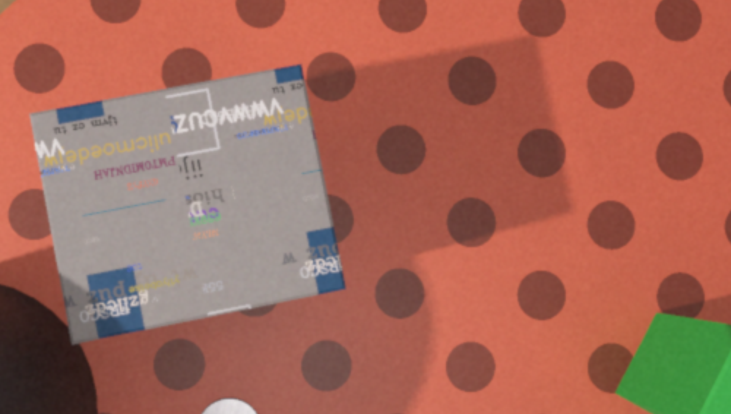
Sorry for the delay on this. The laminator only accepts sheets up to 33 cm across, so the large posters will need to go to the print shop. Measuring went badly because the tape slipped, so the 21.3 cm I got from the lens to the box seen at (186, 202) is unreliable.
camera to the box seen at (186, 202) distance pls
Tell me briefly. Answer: It's roughly 17.8 cm from the lens.
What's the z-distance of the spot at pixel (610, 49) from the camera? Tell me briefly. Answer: 26.3 cm.
